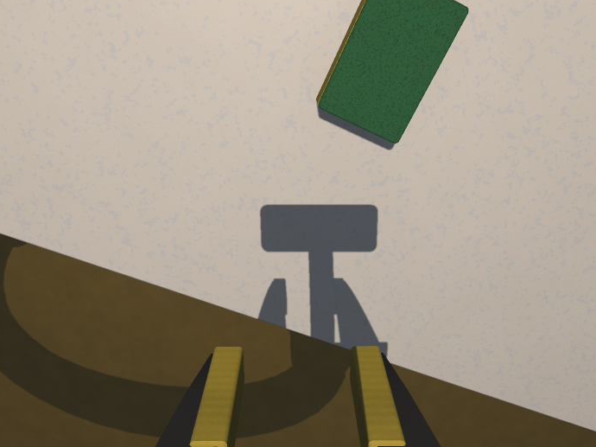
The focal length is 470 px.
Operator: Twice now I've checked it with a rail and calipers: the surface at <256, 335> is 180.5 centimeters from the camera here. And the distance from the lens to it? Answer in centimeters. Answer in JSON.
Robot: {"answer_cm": 180.5}
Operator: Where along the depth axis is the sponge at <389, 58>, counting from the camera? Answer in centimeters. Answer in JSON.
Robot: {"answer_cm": 39.1}
